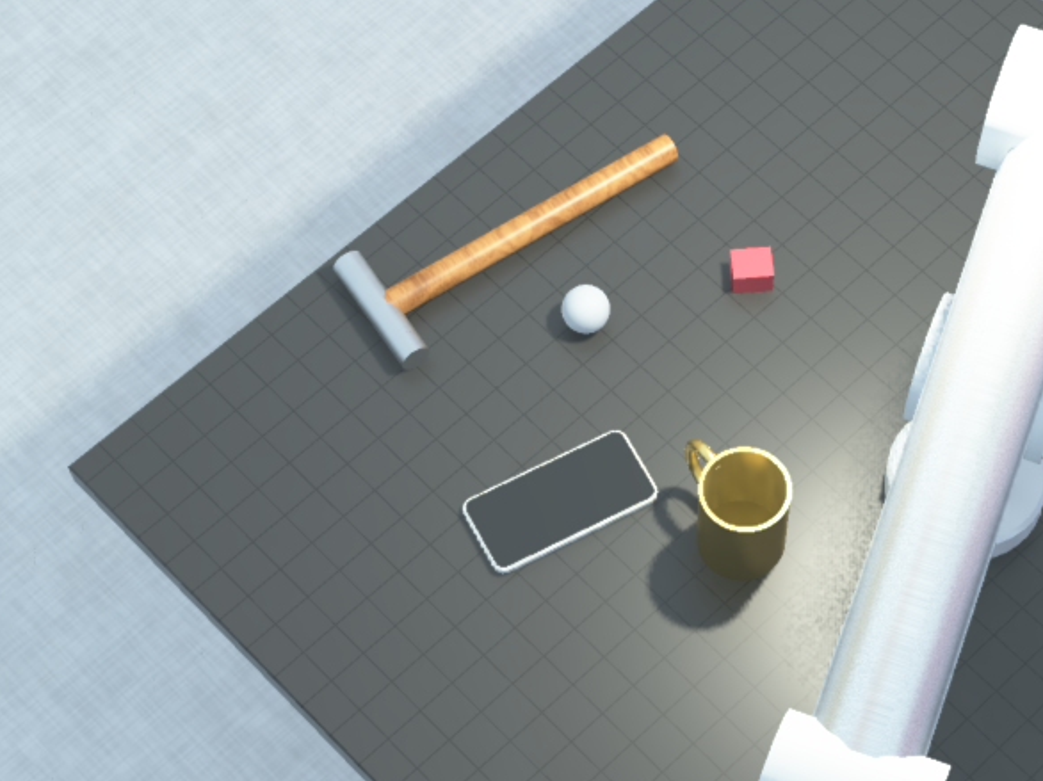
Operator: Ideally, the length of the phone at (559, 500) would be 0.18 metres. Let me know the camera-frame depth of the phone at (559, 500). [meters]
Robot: Its depth is about 2.02 metres.
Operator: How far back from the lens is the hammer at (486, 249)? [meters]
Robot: It's about 2.1 metres away.
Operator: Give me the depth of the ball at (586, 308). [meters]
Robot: The ball at (586, 308) sits about 2.06 metres away.
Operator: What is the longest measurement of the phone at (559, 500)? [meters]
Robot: I'd put the phone at (559, 500) at 0.14 metres.
